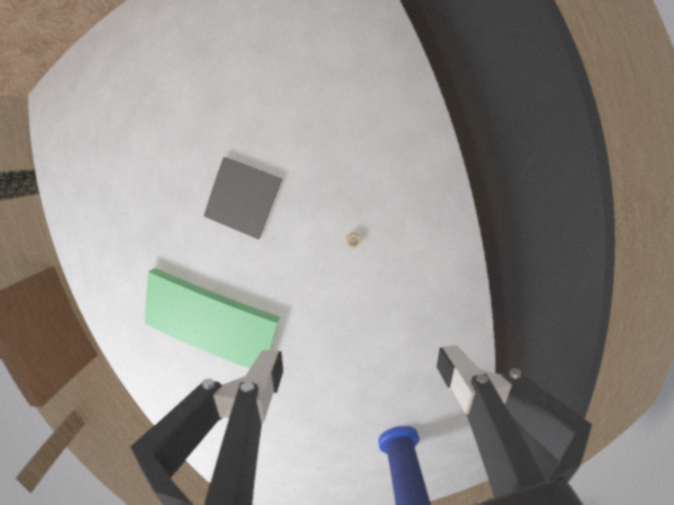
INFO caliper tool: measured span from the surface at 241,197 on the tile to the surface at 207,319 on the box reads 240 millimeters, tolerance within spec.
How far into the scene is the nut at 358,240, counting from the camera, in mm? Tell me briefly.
The depth is 474 millimeters.
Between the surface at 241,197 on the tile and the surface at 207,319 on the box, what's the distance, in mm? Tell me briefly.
I get 240 millimeters.
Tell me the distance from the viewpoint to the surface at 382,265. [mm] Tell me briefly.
The camera is 498 millimeters from the surface at 382,265.
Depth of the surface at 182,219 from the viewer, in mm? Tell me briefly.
That's 472 millimeters.
